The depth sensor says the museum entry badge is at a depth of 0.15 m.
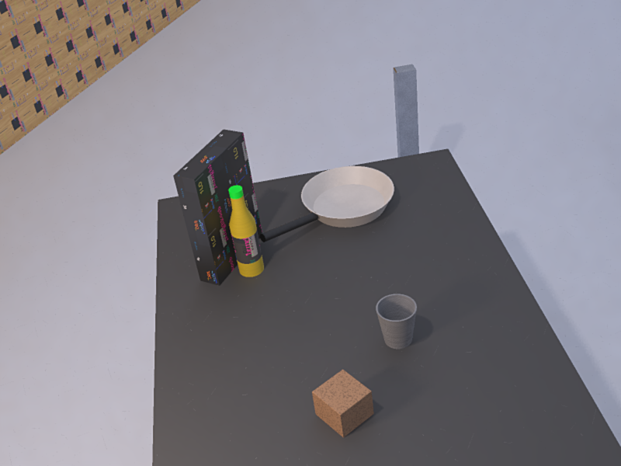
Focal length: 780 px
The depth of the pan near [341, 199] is 2.06 m.
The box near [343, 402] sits 1.43 m from the camera.
